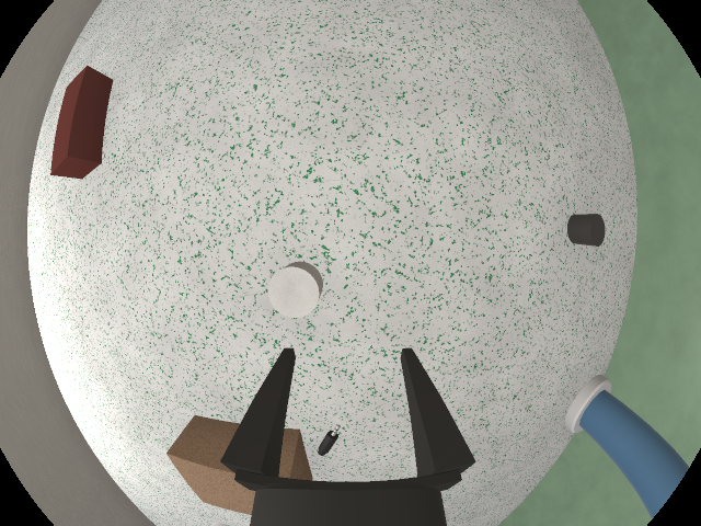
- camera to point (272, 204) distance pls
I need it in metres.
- 0.157 meters
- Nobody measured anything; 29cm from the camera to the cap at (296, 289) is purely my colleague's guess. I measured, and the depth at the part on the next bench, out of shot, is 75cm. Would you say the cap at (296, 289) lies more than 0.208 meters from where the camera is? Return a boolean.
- false
